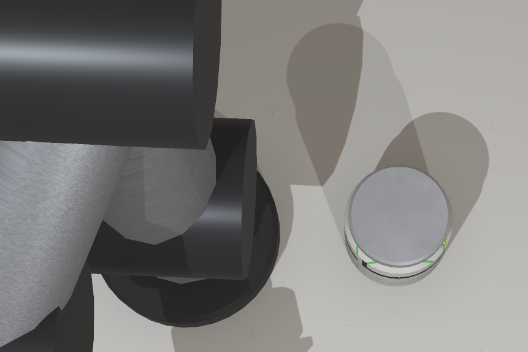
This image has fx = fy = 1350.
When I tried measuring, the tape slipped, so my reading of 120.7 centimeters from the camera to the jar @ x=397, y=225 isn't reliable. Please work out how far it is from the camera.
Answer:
It's 97.2 centimeters away.
